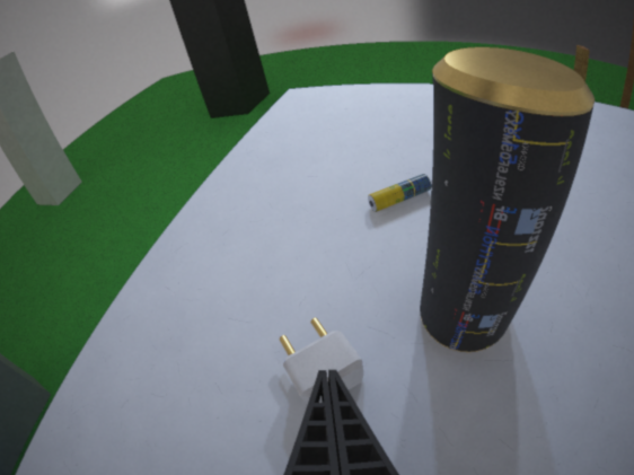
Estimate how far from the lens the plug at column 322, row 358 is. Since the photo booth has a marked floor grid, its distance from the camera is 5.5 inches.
5.5 inches

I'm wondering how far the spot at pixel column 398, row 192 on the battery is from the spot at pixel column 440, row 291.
4.6 inches

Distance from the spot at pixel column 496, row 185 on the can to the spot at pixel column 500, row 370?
4.3 inches

